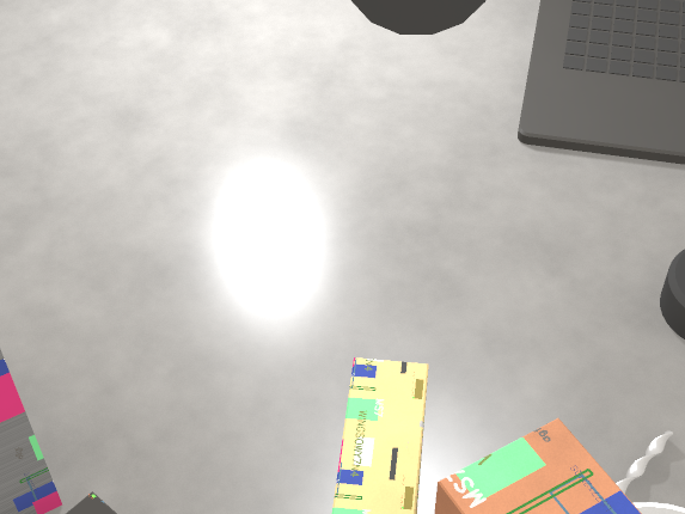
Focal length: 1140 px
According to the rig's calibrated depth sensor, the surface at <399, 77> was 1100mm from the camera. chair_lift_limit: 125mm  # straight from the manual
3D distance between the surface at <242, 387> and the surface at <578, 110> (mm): 414
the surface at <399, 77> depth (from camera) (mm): 1100
